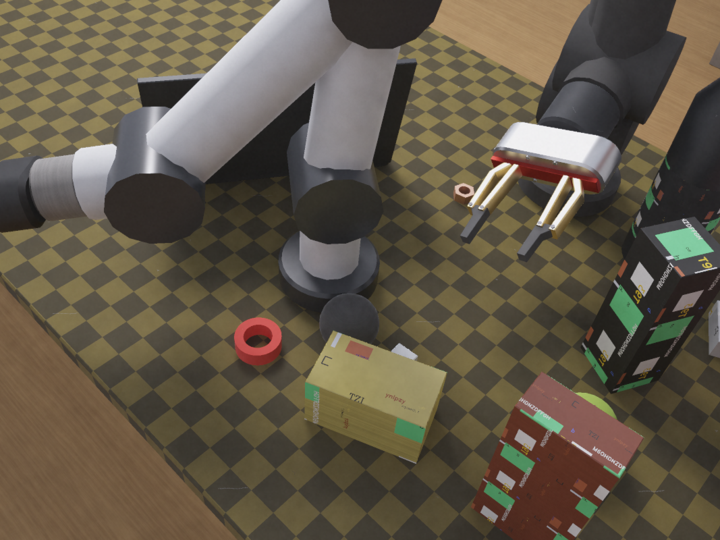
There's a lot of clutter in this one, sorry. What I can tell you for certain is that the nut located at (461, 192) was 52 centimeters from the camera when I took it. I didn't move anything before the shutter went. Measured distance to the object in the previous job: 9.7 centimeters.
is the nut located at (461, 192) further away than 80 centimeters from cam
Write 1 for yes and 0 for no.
0
